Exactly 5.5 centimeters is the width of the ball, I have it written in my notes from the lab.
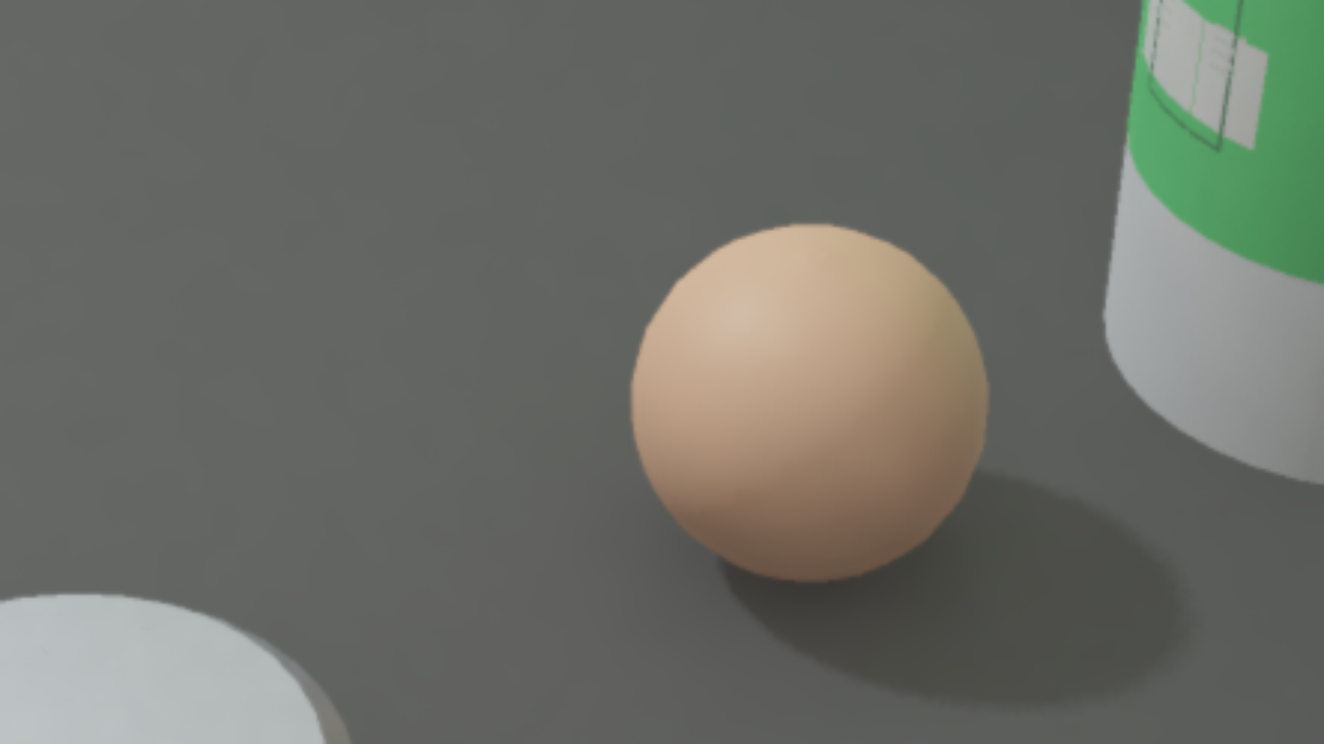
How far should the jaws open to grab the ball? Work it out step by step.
Real size ≈ 5.5 cm (given)
Answer: 5.5 cm
